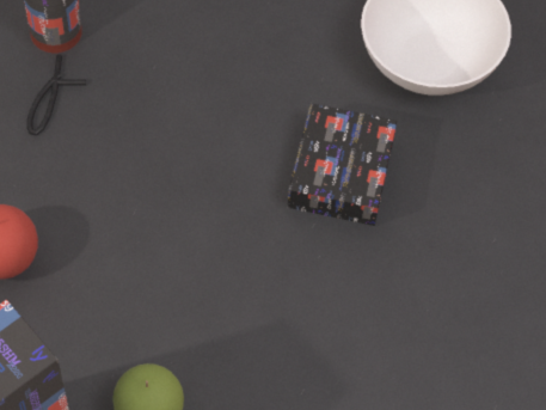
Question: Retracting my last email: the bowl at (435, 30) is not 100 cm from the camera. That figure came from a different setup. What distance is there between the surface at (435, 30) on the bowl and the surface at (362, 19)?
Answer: 11 cm

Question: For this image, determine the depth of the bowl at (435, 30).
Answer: 173 cm

